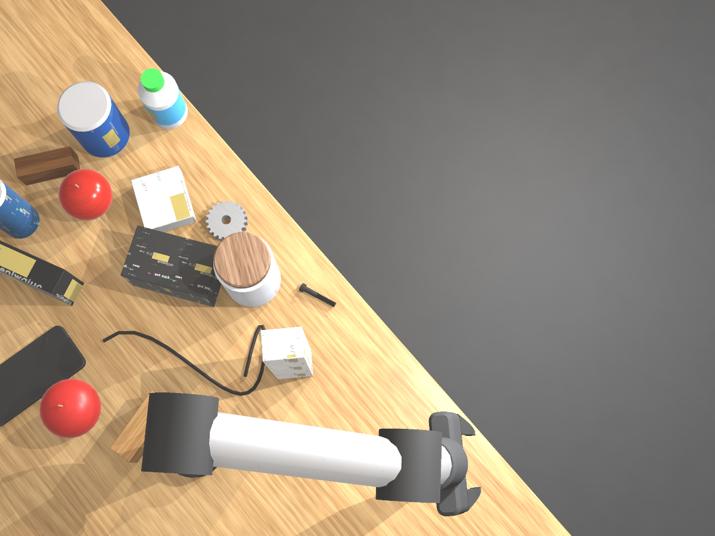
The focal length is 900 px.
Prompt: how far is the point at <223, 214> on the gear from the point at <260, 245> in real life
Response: roughly 153 mm

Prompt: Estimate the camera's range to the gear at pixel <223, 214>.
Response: roughly 1285 mm

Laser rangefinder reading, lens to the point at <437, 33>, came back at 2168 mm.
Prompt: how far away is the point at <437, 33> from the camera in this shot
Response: 2168 mm

